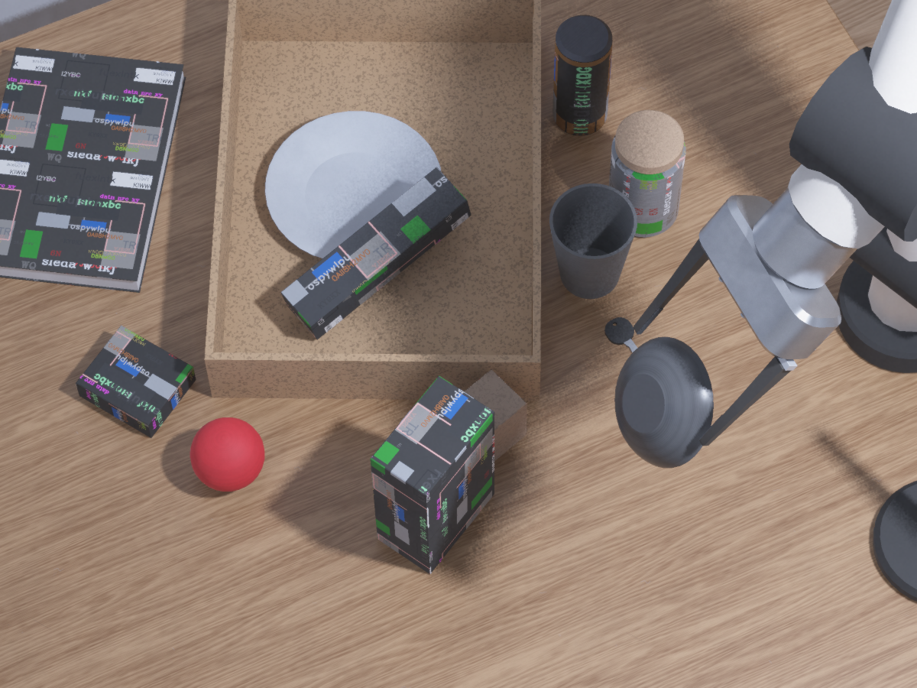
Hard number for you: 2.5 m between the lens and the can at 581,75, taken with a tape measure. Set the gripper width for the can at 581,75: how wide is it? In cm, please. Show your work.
Distance from the camera = 250.0 cm (as stated)
Edge pixels: (554, 73), (609, 77)
Size in pixels = sqrt((609 - 554)^2 + (77 - 73)^2) = 55 px
Focal length ≈ 2680 px
Real size = distance from the camera * size in pixels / focal length = 250.0 * 55 / 2680 = 5.1 cm
